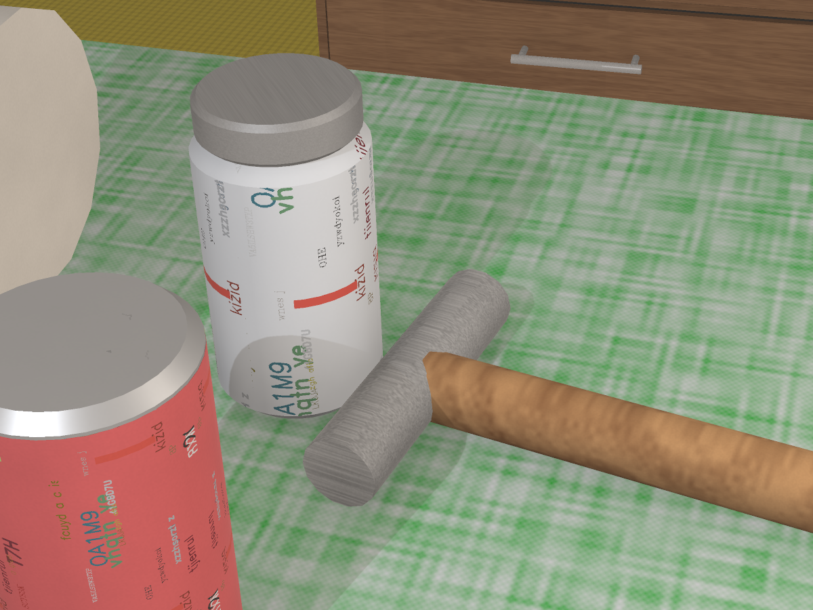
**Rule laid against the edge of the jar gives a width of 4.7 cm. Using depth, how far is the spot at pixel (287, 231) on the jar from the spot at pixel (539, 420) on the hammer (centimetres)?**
The spot at pixel (287, 231) on the jar and the spot at pixel (539, 420) on the hammer are 8.3 cm apart.

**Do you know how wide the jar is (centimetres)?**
The width of the jar is 4.7 cm.

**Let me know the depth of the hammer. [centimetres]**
The distance from the camera to the hammer is 38.9 cm.

